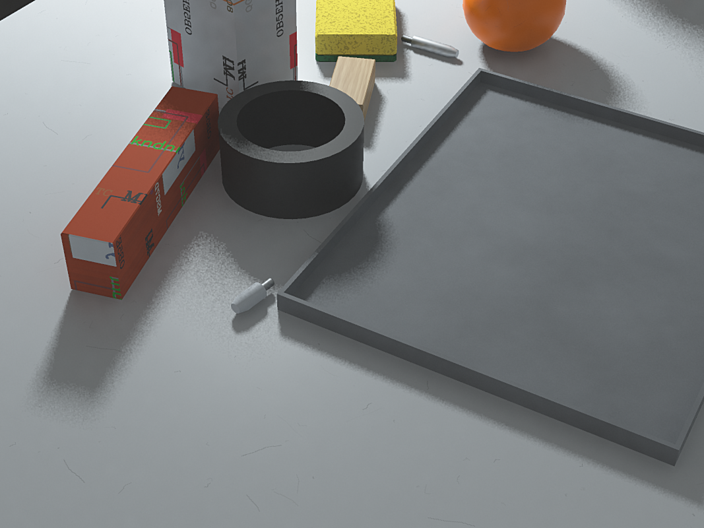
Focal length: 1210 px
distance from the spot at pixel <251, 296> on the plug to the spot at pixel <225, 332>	0.03 metres.
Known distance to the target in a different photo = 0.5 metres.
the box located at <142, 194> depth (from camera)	0.78 metres.
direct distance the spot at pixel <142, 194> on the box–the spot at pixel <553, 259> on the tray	0.27 metres.
